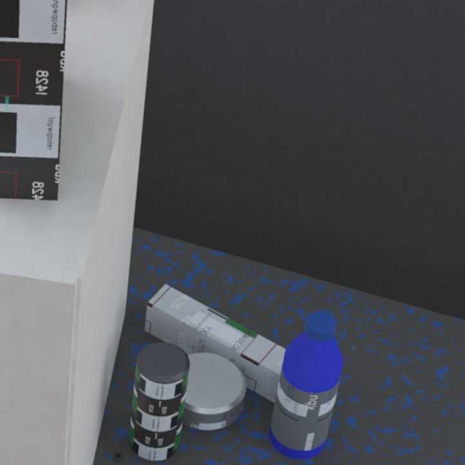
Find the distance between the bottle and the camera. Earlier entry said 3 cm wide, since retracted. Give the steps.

True span ~ 5.8 cm
Opposite edges: (280, 378), (337, 391)
Apparent span = sqrt((337 - 280)**2 + (391 - 378)**2) = 58 px
Focal length ~ 1790 px
Depth = focal length * true span / apparent span = 1790 * 5.8 / 58 = 179.0 cm
